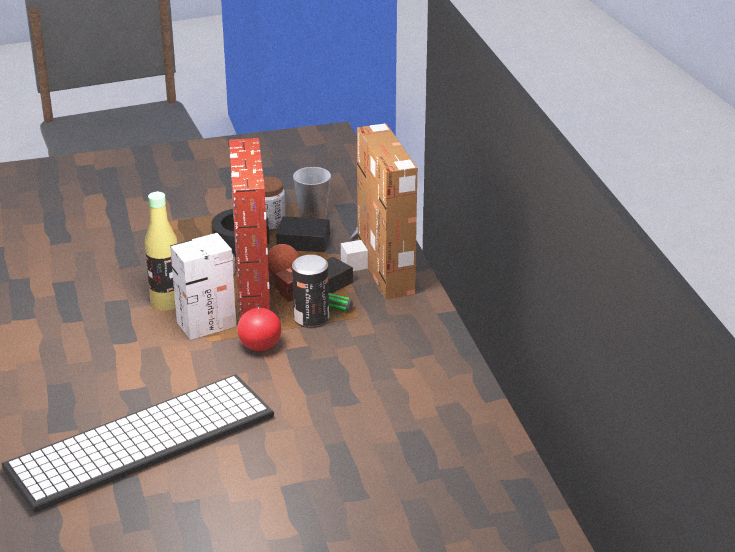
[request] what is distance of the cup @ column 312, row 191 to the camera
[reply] 9.6 feet.
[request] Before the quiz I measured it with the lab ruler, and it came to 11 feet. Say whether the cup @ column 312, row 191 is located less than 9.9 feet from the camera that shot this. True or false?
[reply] False.
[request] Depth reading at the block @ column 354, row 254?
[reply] 10.6 feet.
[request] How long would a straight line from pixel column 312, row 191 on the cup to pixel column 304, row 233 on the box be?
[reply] 0.4 feet.
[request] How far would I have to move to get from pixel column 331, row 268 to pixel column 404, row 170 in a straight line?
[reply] 1 foot.
